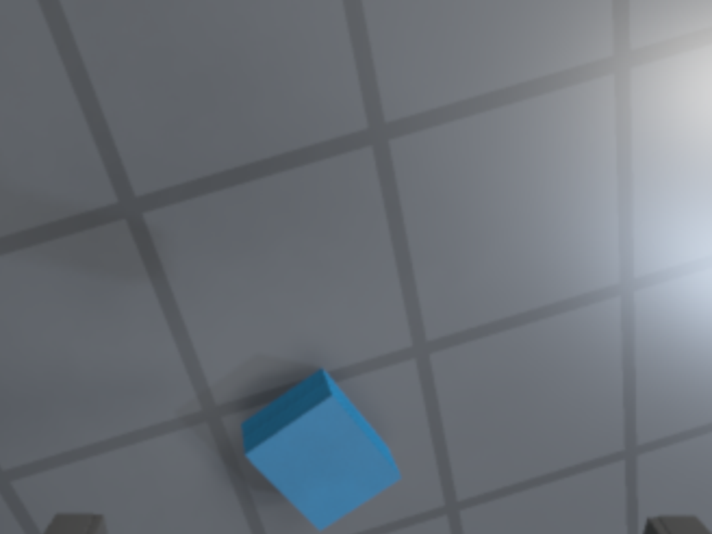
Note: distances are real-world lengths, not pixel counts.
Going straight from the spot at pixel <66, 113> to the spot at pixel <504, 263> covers 4 inches.
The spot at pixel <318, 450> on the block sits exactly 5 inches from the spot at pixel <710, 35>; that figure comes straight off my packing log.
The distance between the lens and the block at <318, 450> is 6 inches.
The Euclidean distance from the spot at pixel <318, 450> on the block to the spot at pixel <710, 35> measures 5 inches.
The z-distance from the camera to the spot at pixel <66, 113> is 5 inches.
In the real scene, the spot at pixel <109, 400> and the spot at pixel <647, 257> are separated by 5 inches, point to point.
